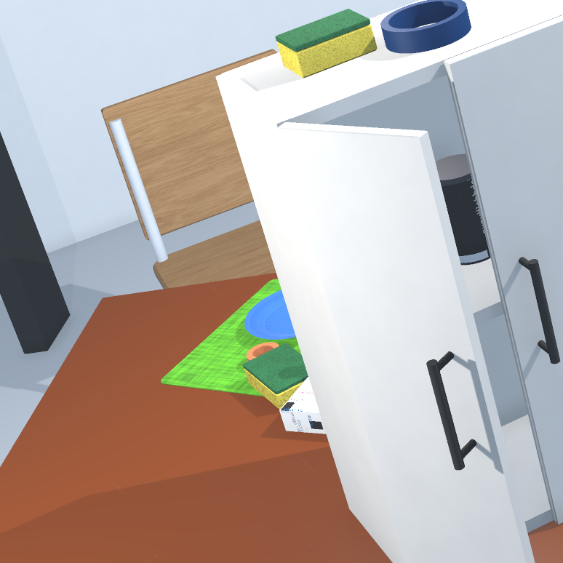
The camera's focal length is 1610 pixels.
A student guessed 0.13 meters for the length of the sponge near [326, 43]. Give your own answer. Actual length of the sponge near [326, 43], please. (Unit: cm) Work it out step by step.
Depth: about 169.2 cm
Edges: (282, 59), (371, 26)
Size in pixels = sqrt((371 - 282)^2 + (59 - 26)^2) = 95 px
Real size = depth * size in pixels / focal length = 169.2 * 95 / 1610 = 10.0 cm
